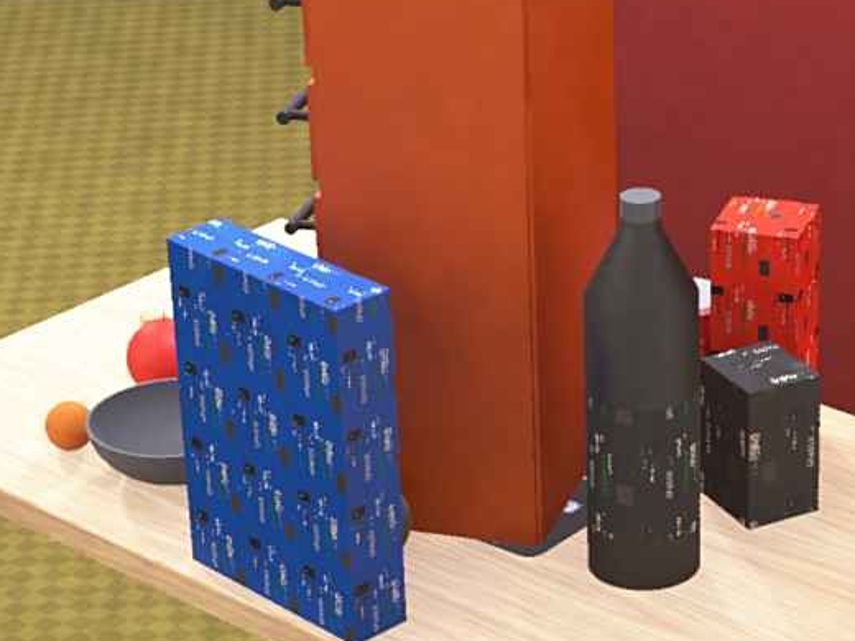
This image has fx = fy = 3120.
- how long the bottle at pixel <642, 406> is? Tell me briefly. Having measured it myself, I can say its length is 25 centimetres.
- Based on your figure, 25 centimetres.
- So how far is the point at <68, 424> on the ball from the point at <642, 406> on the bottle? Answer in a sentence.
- It comes to 43 centimetres.
